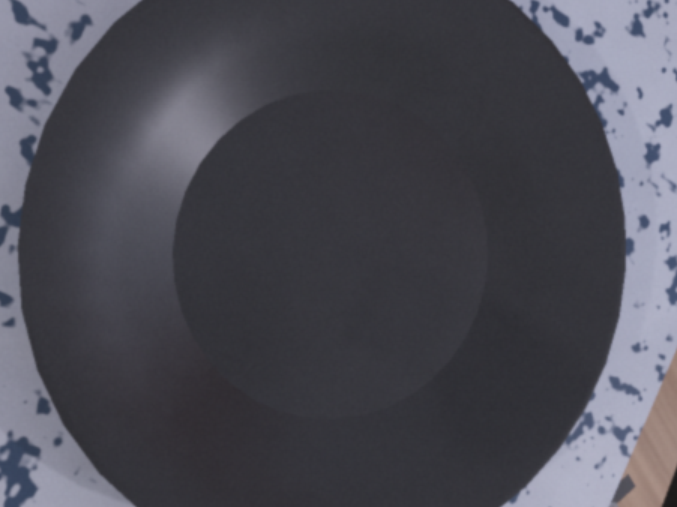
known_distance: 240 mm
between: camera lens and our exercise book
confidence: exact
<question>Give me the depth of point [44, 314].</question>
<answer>about 179 mm</answer>
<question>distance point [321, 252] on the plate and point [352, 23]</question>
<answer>about 67 mm</answer>
